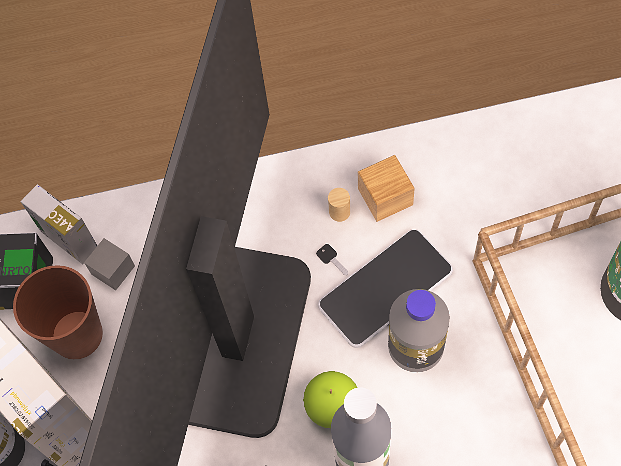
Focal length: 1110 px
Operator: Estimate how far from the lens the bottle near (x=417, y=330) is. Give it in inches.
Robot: 45.8in
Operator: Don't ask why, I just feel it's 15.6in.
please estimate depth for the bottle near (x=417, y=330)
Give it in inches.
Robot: 45.8in
